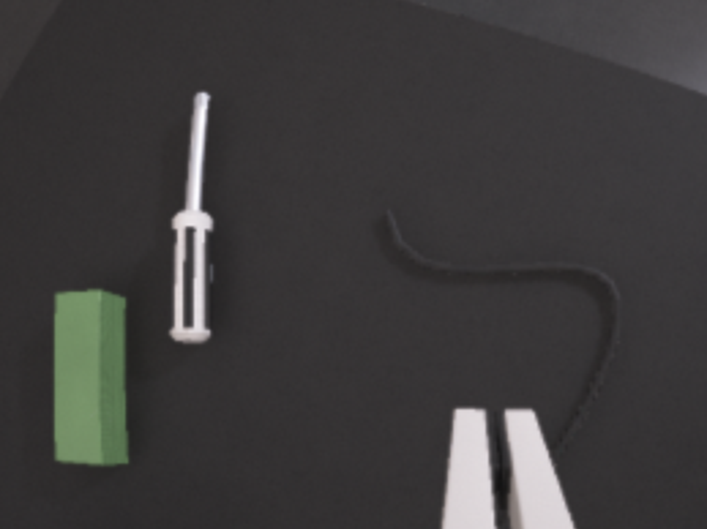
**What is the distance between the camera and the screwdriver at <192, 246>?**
30.7 centimeters.

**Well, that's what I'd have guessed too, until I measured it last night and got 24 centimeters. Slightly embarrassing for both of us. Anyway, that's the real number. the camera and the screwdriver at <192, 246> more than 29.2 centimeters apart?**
no

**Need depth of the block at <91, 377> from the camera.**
23.6 centimeters from the camera.

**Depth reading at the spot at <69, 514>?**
24.8 centimeters.

